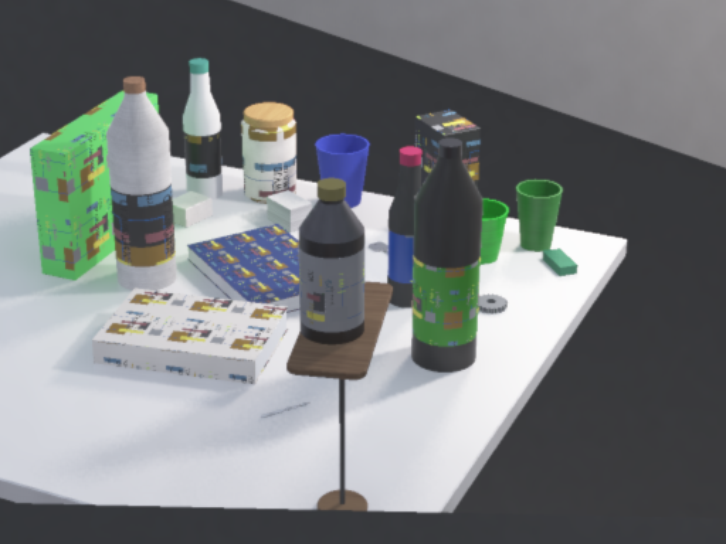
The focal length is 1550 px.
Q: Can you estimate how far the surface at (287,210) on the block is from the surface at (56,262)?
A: I'd say 0.37 m.
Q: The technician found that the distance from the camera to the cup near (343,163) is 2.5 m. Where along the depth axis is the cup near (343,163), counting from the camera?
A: The stated value is 2.5 m.
